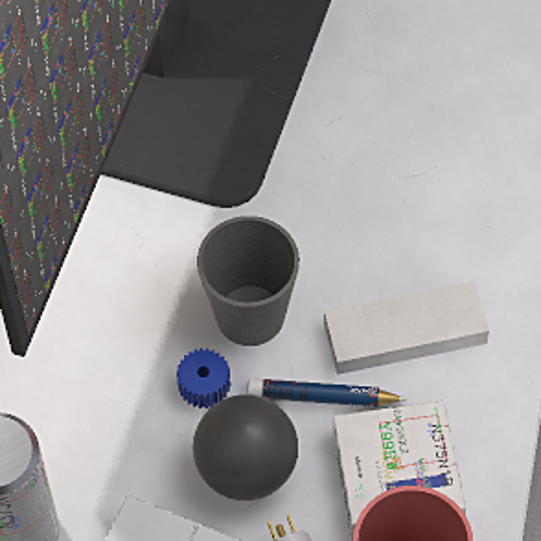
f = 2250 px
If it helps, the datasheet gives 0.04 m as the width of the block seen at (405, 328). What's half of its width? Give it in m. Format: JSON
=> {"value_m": 0.02}
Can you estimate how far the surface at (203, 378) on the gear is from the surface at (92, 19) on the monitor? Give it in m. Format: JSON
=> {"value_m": 0.26}
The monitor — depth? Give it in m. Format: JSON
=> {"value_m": 1.28}
